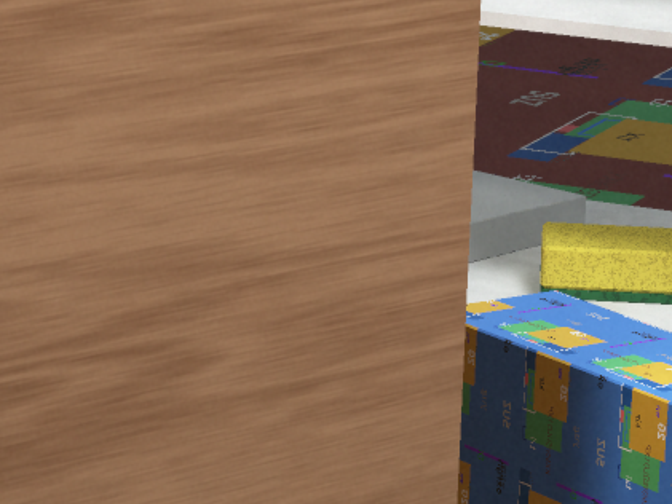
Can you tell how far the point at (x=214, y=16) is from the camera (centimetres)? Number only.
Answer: 121.5
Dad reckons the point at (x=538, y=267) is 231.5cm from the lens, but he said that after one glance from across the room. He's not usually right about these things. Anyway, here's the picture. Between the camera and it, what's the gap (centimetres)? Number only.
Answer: 235.1
